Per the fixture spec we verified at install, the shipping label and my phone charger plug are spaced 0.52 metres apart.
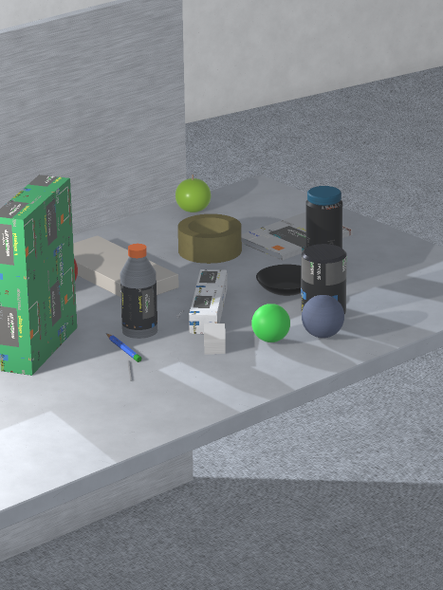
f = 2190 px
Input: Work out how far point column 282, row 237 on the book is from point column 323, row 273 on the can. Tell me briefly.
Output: About 0.35 metres.
